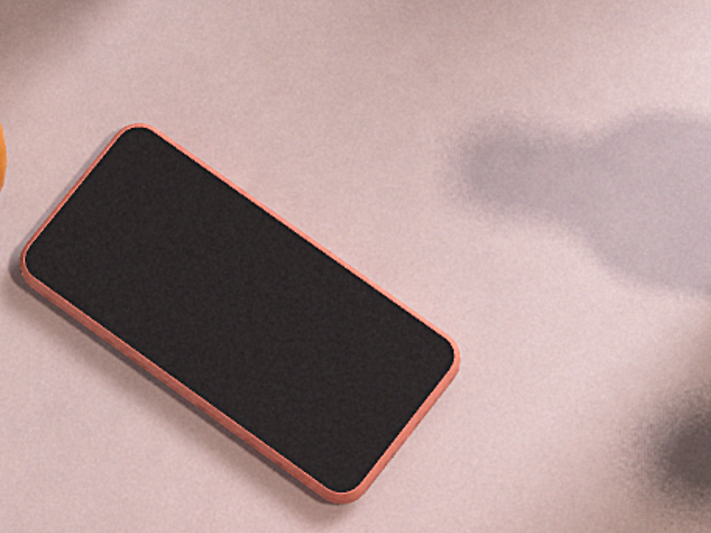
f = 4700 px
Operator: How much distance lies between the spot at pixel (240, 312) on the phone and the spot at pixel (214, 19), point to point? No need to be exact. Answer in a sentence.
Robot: The vector from the spot at pixel (240, 312) on the phone to the spot at pixel (214, 19) has a length of 0.1 m.
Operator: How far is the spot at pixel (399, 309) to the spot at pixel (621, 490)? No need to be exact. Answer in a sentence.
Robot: Taking depth into account, the spot at pixel (399, 309) and the spot at pixel (621, 490) are 0.1 m apart.
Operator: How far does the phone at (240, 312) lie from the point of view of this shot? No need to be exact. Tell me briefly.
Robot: The phone at (240, 312) is at a depth of 1.6 m.
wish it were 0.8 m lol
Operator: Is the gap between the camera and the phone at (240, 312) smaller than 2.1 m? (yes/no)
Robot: Yes.
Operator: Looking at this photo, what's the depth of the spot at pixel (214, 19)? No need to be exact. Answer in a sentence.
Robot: The scene depth at the spot at pixel (214, 19) is 1.6 m.
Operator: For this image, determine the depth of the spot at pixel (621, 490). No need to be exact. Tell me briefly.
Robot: The spot at pixel (621, 490) sits 1.6 m from the camera.
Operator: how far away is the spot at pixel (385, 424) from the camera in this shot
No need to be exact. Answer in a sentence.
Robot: In camera coordinates, the spot at pixel (385, 424) has a depth of 1.6 m.
